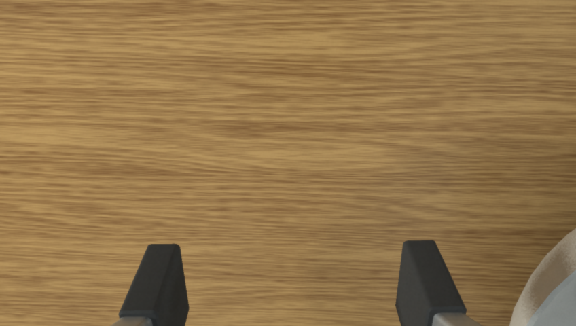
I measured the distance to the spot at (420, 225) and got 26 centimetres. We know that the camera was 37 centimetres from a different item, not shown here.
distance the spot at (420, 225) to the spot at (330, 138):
7 centimetres
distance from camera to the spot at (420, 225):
26 centimetres
